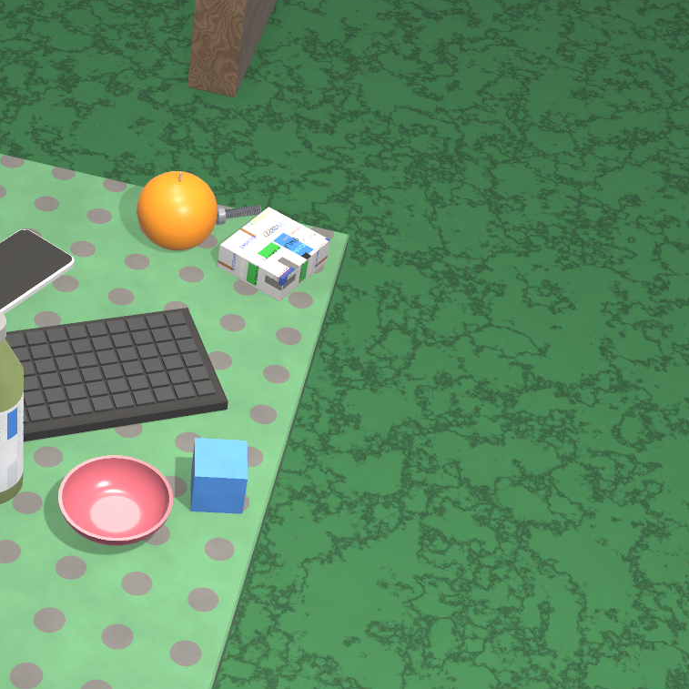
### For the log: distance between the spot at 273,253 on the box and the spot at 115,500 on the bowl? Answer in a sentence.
They're about 0.3 metres apart.

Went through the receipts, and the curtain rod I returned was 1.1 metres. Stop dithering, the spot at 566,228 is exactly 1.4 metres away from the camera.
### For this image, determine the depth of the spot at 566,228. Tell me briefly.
Depth: 1.4 metres.

